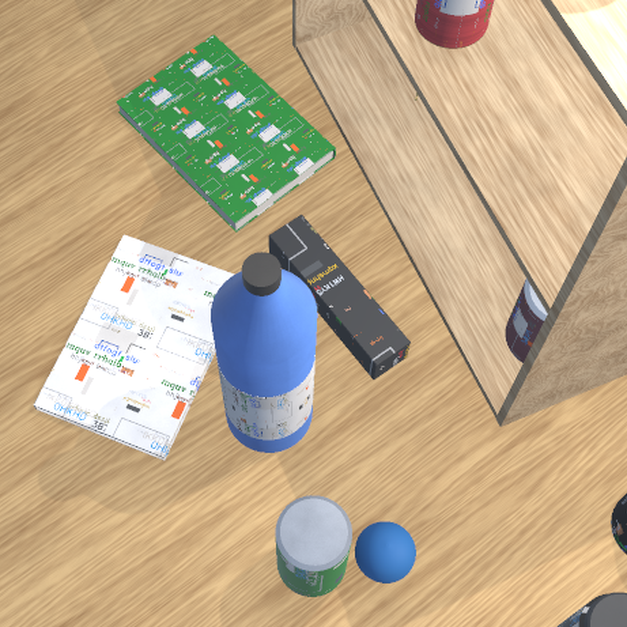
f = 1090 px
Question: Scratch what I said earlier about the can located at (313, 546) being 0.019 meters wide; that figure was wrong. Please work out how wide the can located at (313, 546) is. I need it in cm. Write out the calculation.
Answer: Distance ≈ 92.7 cm
Edge pixels: (276, 546), (350, 546)
Size in the image = 350 − 276 = 74 px
True size = distance × size in the image ÷ focal length = 92.7 × 74 ÷ 1090 = 6.3 cm
